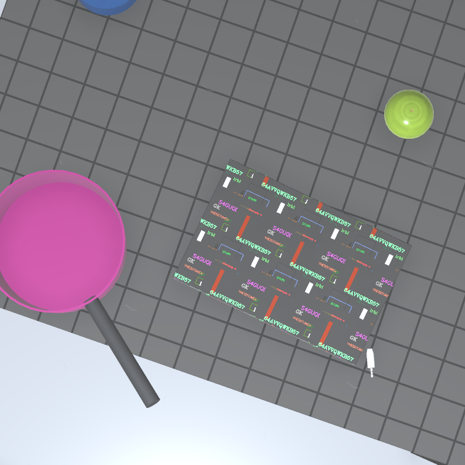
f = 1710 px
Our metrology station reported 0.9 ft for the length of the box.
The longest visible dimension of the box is 0.9 ft.
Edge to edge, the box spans 0.6 ft.
